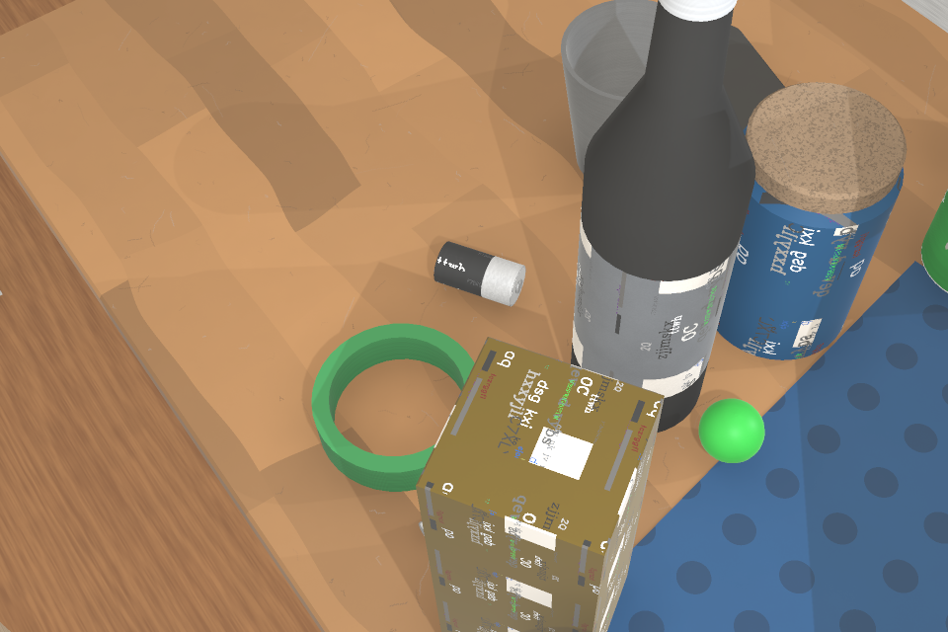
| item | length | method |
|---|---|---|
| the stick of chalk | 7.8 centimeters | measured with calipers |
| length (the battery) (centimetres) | 5.4 |
